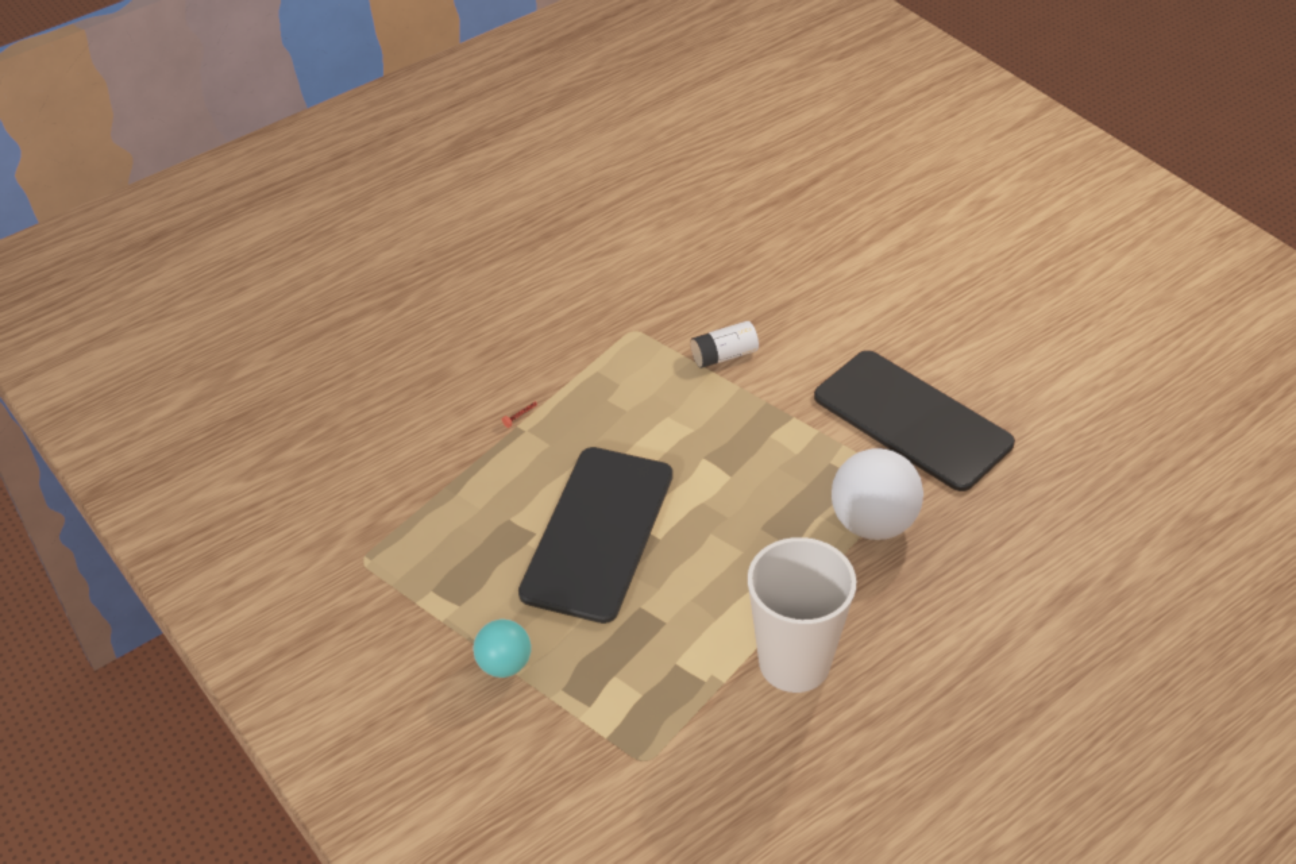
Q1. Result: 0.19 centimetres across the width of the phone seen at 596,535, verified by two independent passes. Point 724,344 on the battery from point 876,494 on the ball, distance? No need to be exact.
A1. 22 centimetres

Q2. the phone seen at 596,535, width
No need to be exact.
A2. That 0.19 centimetres doesn't fit this picture. I'd estimate 8 centimetres.

